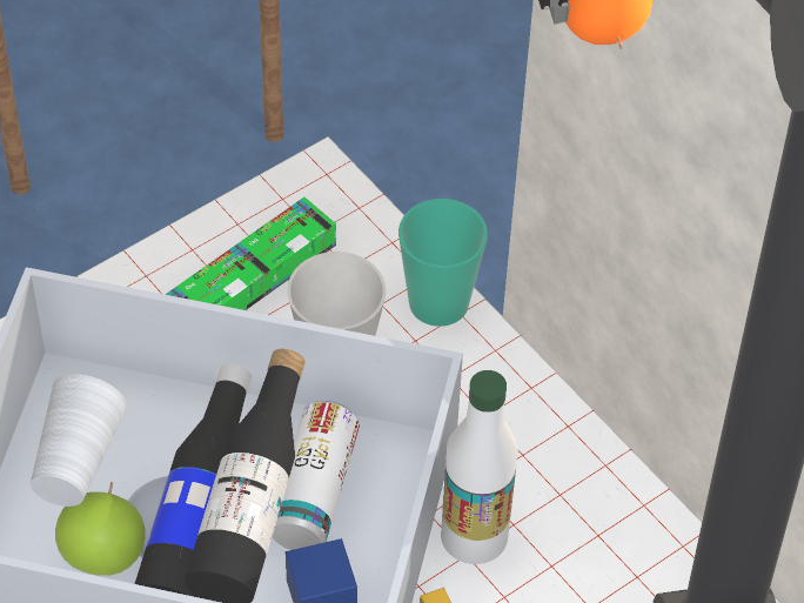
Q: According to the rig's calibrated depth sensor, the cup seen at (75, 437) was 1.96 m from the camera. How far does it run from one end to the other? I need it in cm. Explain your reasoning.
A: Depth ≈ 196.0 cm, as given
Edges: (64, 506), (94, 378)
Apparent span = √((94 - 64)² + (506 - 378)²) = 131 px
Focal length ≈ 2310 px
Physical span = depth · apparent span / focal length = 196.0 · 131 / 2310 = 11.1 cm
